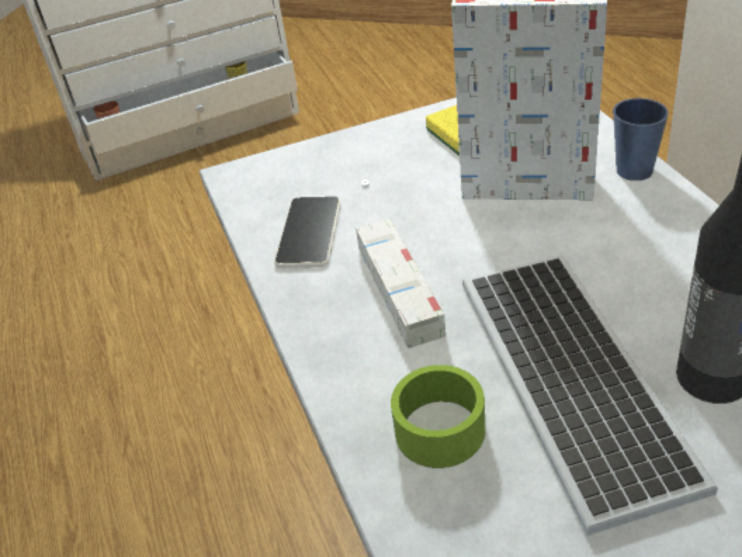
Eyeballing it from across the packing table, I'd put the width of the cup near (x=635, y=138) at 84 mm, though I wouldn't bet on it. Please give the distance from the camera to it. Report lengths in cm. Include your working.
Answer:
Physical size: about 6.0 cm
Endpoints: (614, 139), (661, 139)
Size in the image = 661 - 614 = 47 px
Focal length: about 860 px
Depth = focal length * physical size / size in the image = 860 * 6.0 / 47 = 109.8 cm
